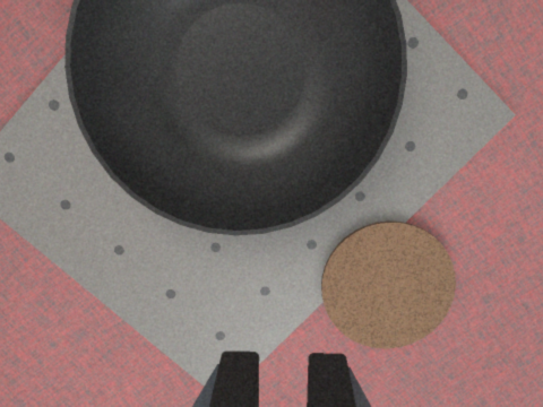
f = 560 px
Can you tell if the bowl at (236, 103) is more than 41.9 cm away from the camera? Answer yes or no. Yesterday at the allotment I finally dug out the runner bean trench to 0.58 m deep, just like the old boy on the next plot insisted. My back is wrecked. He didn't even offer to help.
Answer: No.
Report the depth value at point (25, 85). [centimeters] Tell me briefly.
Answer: 35.6 cm, roughly.
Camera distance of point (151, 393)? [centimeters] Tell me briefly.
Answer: The camera is 40.5 cm from point (151, 393).
